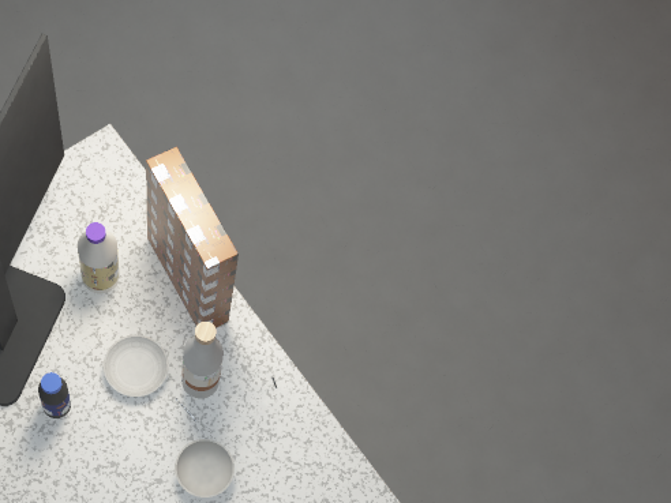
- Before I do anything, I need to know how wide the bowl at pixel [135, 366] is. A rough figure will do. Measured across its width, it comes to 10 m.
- I think there's been a mix-up: it looks like 10 centimetres, not 10 m.
